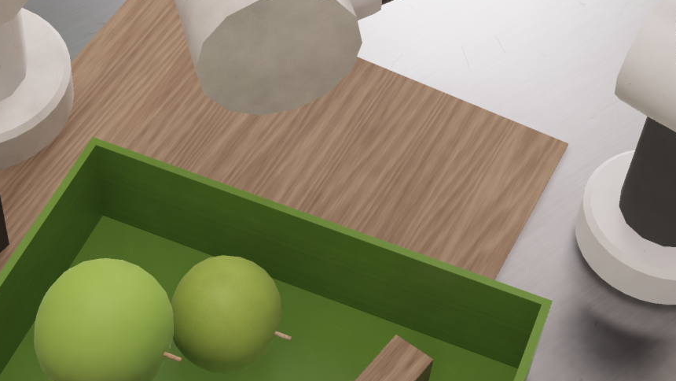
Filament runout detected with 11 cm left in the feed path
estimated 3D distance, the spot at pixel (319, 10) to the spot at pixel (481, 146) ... 19 cm
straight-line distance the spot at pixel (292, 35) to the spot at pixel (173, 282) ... 18 cm
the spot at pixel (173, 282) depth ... 91 cm
